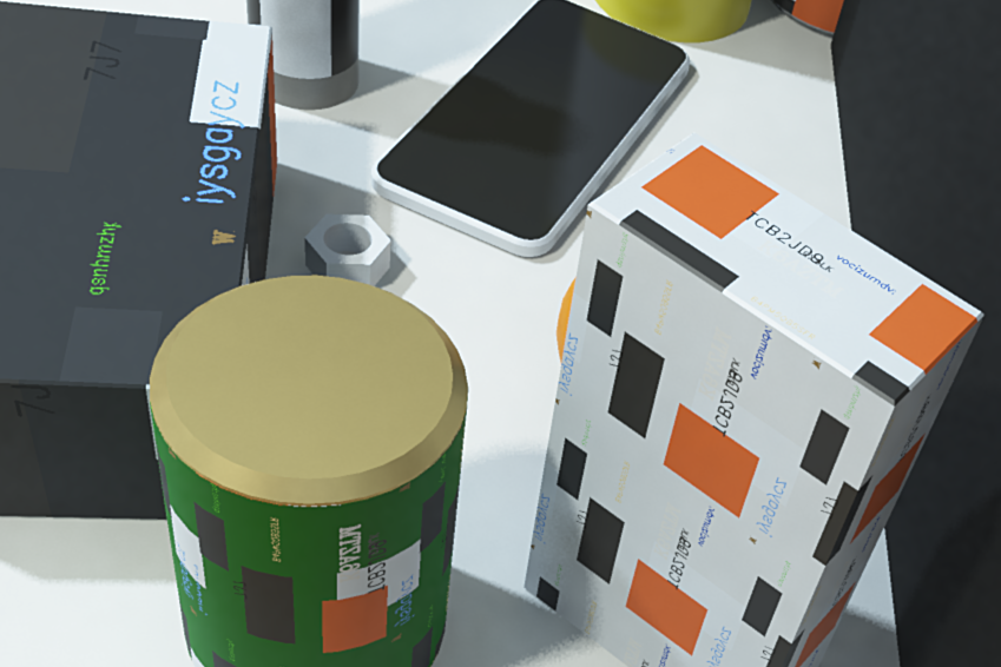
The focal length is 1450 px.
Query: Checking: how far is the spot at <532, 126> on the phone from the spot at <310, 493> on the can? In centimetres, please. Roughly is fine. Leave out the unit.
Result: 30
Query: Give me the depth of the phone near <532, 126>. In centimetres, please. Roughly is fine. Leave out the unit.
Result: 58
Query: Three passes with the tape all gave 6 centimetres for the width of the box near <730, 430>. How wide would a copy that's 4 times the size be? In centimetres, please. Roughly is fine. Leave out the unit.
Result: 24
